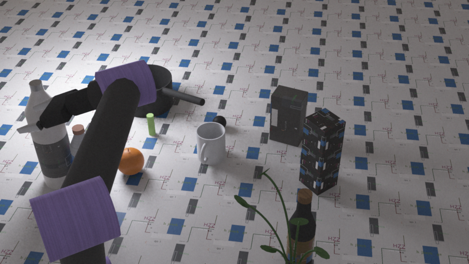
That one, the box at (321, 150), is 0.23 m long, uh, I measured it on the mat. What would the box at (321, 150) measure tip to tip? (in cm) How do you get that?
Physical span = 23.0 cm (from the question)
So the length is 23.0 cm.
